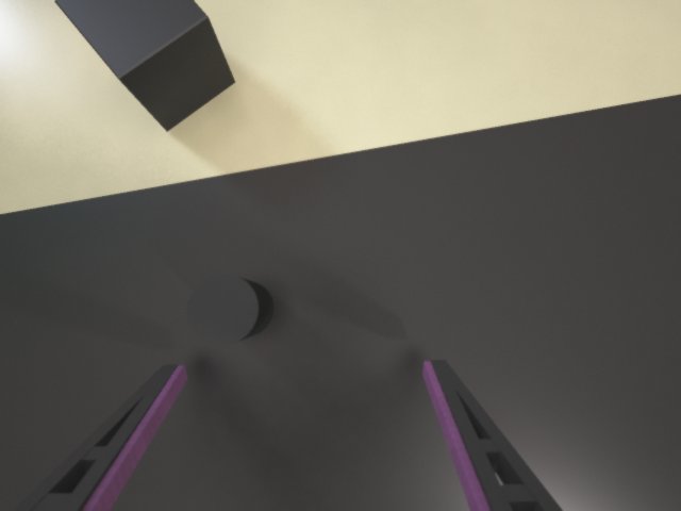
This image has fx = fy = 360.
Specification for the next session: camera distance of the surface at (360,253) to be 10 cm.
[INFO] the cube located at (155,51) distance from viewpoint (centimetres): 9.5
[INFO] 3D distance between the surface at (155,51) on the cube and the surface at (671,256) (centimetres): 17.4
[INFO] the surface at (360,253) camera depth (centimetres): 11.8
